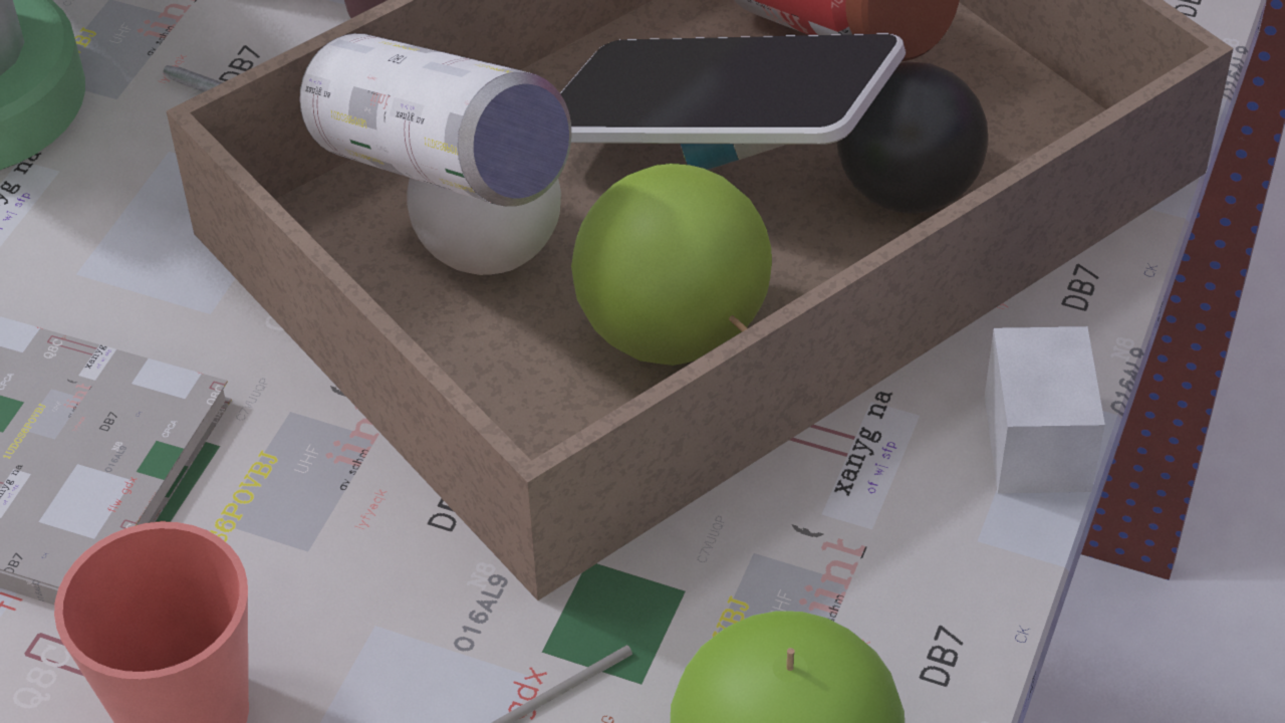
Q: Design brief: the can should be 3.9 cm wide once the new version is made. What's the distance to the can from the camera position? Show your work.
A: Physical size ≈ 5.2 cm
Opposite edges: (419, 180), (451, 54)
Apparent size = √((451 - 419)² + (180 - 54)²) = 130 px
Focal length ≈ 2380 px
Distance from the camera = focal length · physical size / apparent size = 2380 · 5.2 / 130 = 95.2 cm
